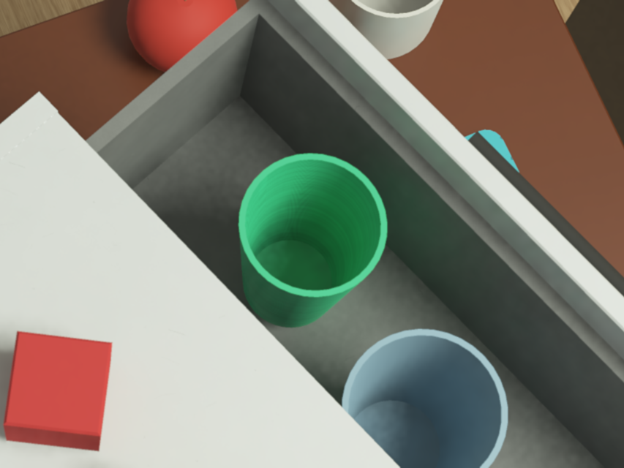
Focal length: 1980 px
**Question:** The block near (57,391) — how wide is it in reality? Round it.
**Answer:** 0.04 meters

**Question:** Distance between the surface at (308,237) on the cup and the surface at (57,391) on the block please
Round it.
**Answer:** 0.26 meters

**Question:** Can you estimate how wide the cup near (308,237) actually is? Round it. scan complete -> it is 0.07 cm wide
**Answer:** I think there's been a mix-up: it looks like 0.07 meters, not 0.07 cm.

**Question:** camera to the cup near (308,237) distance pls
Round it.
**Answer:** 1.06 meters

